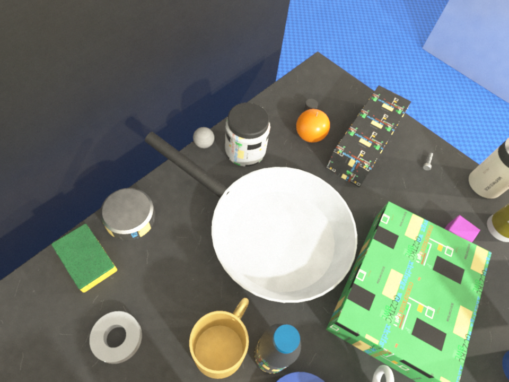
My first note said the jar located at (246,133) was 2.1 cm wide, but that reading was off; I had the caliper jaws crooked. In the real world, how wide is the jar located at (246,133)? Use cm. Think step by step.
Depth ≈ 68.6 cm
Endpoints: (225, 133), (268, 135)
Apparent size = √((268 − 225)² + (135 − 133)²) = 43 px
Focal length ≈ 390 px
Actual size = depth × apparent size / focal length = 68.6 × 43 / 390 = 7.6 cm
